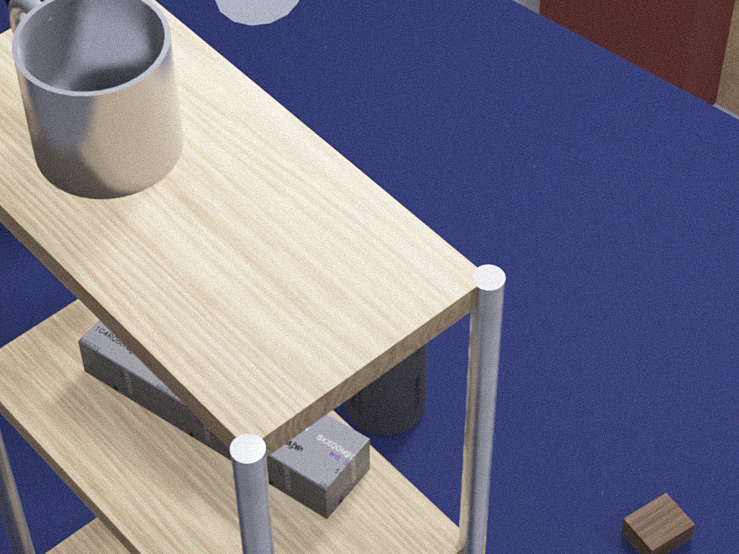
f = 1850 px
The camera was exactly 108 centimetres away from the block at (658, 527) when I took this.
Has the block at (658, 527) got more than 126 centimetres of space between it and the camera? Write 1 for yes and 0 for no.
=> 0
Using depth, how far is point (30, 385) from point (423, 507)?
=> 21 centimetres
